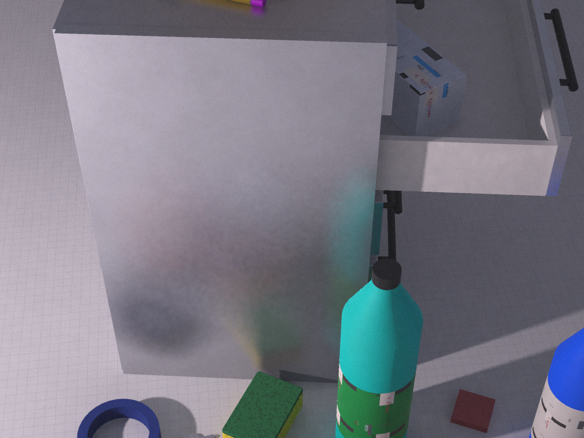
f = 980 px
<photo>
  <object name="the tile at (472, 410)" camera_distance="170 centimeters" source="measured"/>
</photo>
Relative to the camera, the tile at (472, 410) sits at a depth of 170 centimeters.
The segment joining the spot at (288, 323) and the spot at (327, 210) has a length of 27.3 centimeters.
